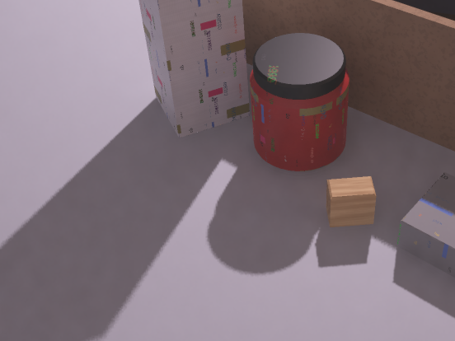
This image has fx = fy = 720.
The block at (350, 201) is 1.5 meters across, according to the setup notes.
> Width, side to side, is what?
Roughly 0.037 meters. The 1.5 meters figure must have the wrong number or unit.
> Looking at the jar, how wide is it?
Approximately 0.078 meters.
